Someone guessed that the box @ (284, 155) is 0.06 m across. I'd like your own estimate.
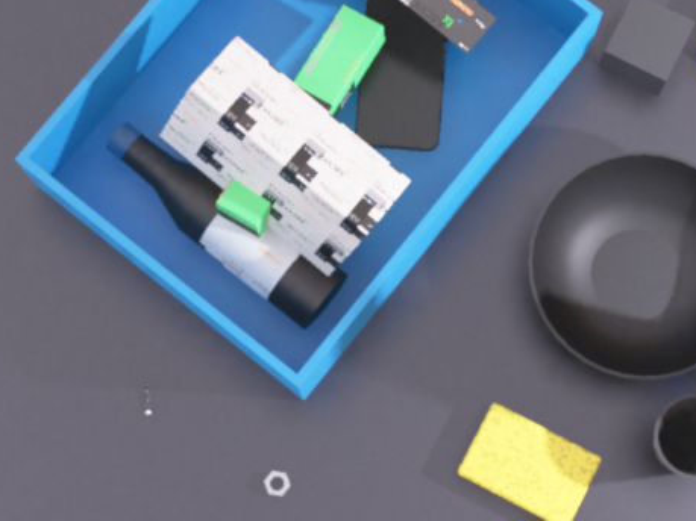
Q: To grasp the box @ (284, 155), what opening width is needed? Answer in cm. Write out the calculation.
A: Depth ≈ 188.8 cm
Opposite edges: (253, 190), (322, 107)
Apparent size = √((322 - 253)² + (190 - 107)²) = 108 px
Focal length ≈ 2300 px
Actual size = depth · apparent size / focal length = 188.8 · 108 / 2300 = 8.9 cm
